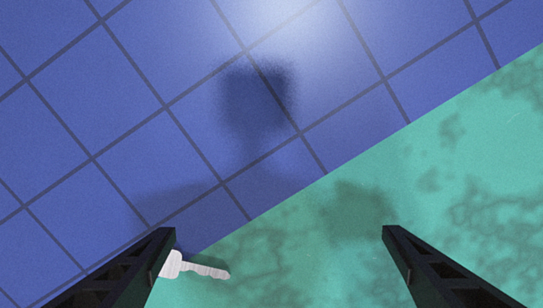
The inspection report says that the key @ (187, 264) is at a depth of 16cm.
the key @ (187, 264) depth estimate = 16cm
